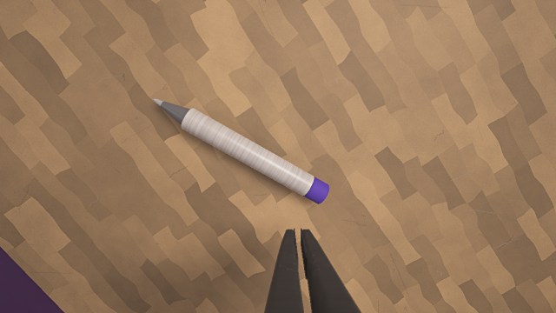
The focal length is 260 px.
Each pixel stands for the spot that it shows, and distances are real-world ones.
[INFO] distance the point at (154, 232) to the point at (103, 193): 0.05 m
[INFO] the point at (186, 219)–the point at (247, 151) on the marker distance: 0.081 m
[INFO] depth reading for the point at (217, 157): 0.208 m
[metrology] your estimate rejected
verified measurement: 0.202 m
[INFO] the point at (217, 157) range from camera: 0.202 m
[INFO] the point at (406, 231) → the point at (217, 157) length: 0.163 m
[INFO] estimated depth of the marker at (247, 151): 0.185 m
